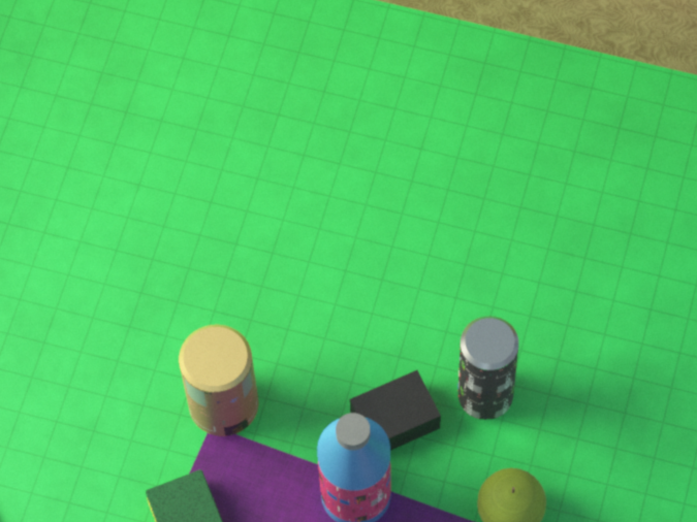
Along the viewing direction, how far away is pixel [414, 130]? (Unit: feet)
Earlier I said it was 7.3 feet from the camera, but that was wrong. 8.3 feet
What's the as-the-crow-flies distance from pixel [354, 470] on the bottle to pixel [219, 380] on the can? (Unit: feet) 0.5 feet
